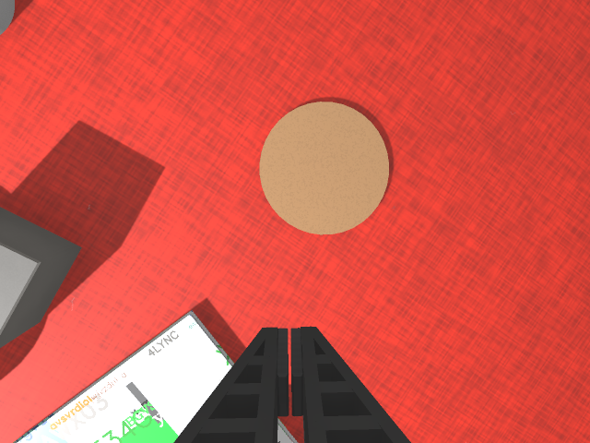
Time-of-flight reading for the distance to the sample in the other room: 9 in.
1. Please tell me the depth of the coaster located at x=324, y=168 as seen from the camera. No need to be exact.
10 in.
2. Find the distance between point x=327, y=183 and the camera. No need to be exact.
10 in.
